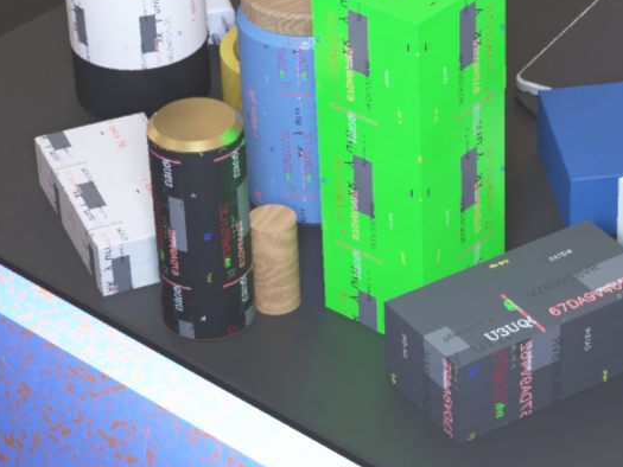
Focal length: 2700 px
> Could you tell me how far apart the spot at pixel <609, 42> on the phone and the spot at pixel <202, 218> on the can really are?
~15.9 inches
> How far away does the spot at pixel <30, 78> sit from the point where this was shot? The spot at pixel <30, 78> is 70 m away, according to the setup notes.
That 70 m doesn't fit this picture. I'd estimate 69.5 inches.
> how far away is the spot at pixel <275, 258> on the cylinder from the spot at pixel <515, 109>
Somewhere around 10.3 inches.
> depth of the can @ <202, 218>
Approximately 57.7 inches.
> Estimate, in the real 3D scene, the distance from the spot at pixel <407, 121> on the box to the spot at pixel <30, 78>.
About 16.5 inches apart.
